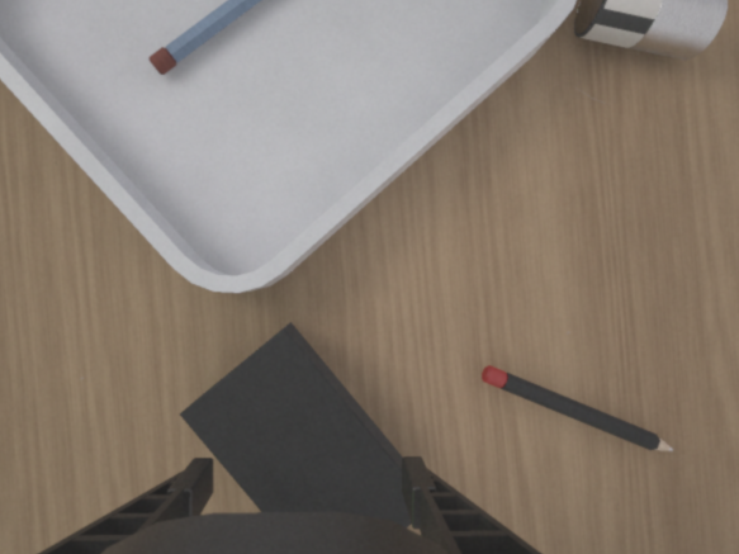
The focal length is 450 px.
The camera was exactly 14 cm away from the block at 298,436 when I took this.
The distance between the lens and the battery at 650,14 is 15.5 cm.
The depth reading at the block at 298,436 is 14 cm.
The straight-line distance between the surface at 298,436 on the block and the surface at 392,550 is 9.2 cm.
